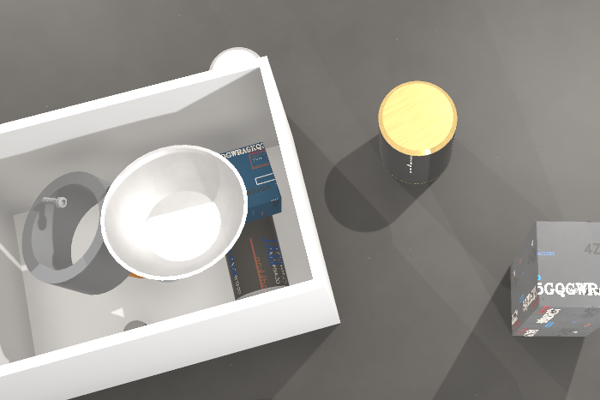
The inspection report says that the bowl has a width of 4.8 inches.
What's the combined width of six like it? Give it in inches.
28.8 inches.

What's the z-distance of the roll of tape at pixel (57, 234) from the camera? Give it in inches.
35.9 inches.

